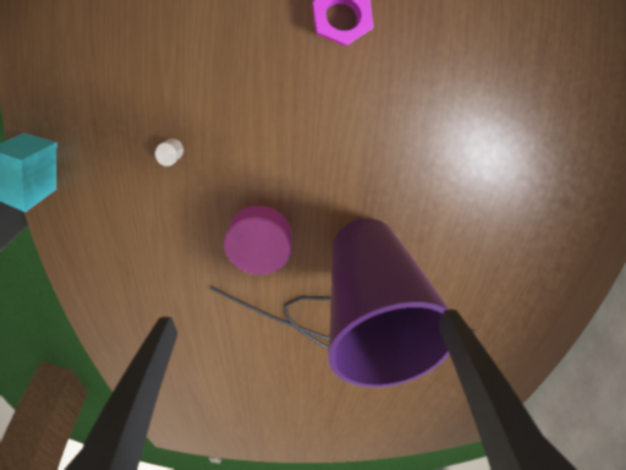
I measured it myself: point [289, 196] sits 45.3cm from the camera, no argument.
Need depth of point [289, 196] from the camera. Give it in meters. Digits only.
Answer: 0.453
